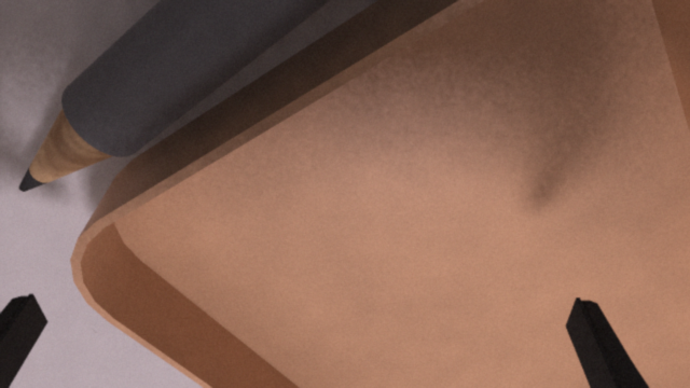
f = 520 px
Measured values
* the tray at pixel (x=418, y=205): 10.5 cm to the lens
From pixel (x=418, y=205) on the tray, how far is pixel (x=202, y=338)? 6 cm
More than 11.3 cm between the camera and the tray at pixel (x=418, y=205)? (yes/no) no
